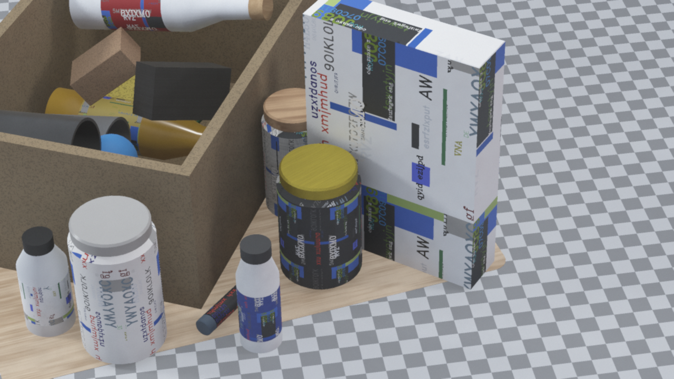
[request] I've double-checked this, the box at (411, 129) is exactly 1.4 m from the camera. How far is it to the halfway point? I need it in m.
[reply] 0.7 m
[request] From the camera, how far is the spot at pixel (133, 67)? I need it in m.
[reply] 1.6 m
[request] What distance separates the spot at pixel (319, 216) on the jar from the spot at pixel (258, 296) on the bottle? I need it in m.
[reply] 0.1 m
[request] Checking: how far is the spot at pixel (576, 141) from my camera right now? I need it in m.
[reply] 1.6 m
